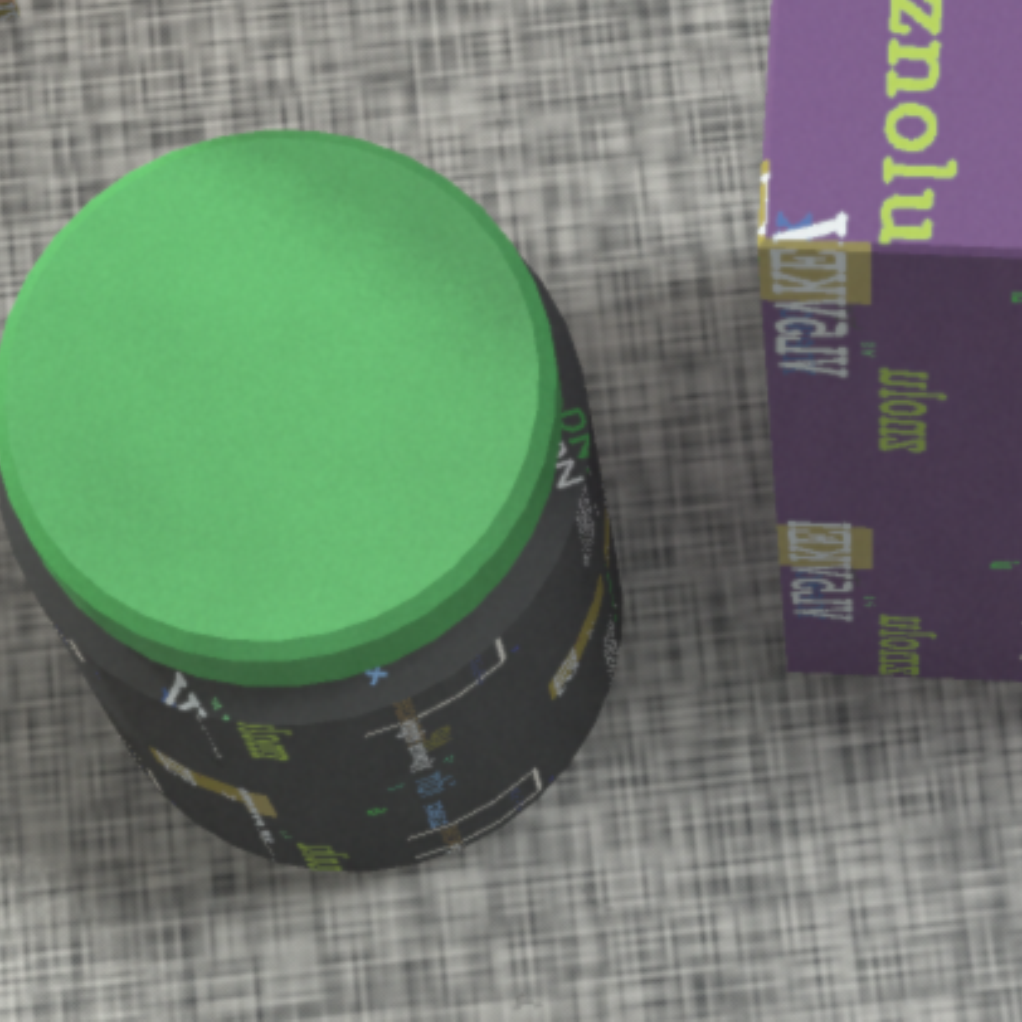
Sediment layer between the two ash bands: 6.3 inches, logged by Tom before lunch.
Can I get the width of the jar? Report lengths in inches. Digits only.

2.8

